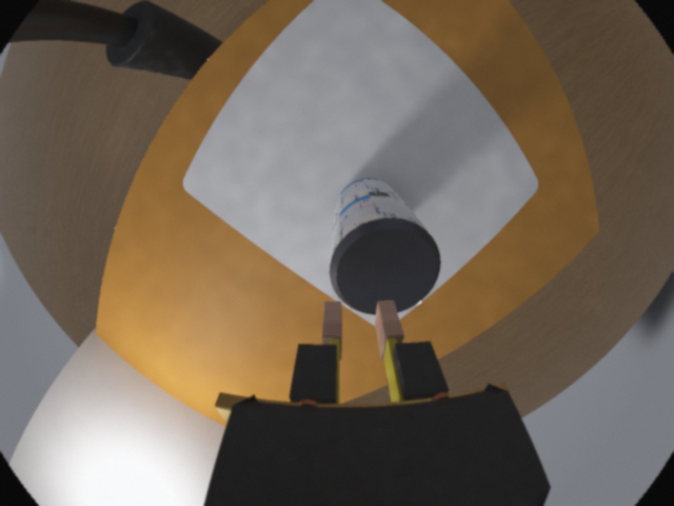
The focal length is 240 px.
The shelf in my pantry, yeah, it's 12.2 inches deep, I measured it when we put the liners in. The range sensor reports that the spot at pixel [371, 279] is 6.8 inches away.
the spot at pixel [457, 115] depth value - 9.6 inches
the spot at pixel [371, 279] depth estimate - 6.8 inches
